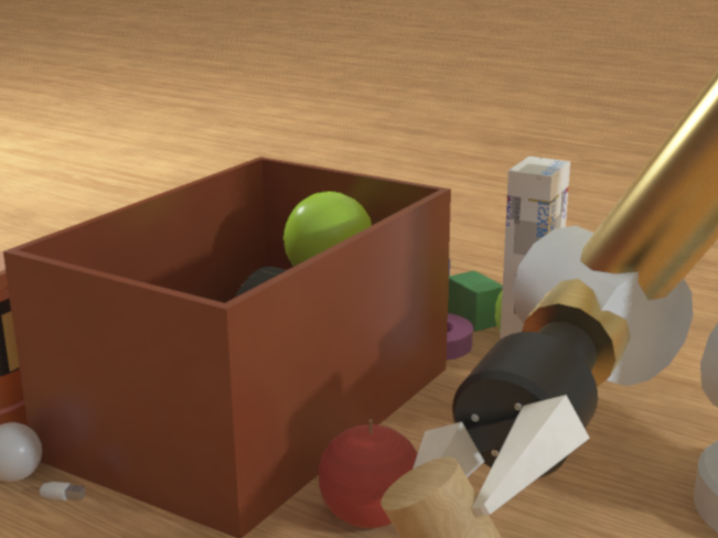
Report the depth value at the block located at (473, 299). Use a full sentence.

In camera coordinates, the block located at (473, 299) has a depth of 39.9 inches.

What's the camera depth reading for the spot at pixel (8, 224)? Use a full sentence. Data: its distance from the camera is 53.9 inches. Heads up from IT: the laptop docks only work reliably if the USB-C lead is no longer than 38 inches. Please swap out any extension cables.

The spot at pixel (8, 224) has a depth from the camera of 53.9 inches.

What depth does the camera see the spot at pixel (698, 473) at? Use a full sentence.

The scene depth at the spot at pixel (698, 473) is 29.4 inches.

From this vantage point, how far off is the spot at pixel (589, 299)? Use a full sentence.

The spot at pixel (589, 299) is at a depth of 29.1 inches.

